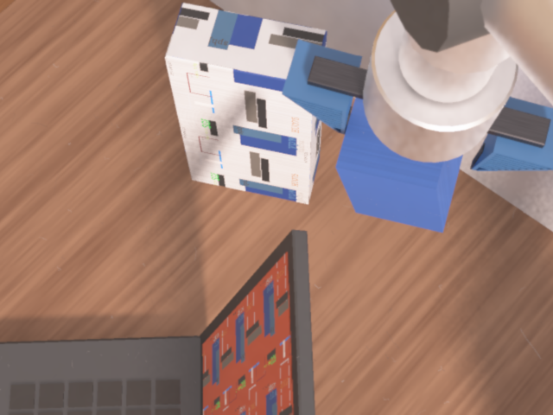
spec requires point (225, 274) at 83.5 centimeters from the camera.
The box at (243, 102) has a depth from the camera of 60.2 centimeters.
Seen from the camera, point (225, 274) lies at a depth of 70.3 centimeters.
